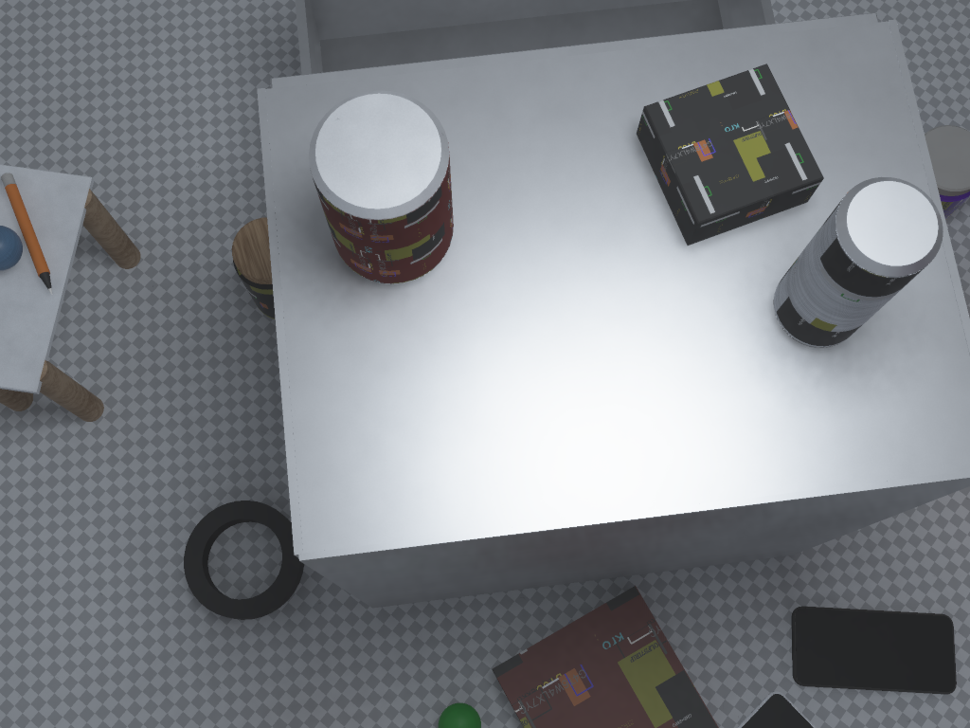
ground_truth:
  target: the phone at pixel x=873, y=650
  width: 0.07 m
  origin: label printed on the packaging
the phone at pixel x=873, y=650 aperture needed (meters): 0.07
